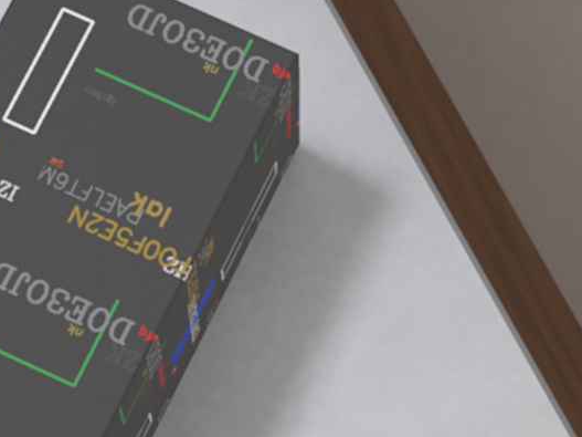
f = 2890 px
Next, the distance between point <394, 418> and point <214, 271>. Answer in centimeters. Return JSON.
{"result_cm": 6.5}
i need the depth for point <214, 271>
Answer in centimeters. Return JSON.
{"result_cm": 74.7}
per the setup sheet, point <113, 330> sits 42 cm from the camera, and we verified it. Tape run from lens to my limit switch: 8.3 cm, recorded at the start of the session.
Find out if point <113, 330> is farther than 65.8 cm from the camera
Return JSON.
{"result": false}
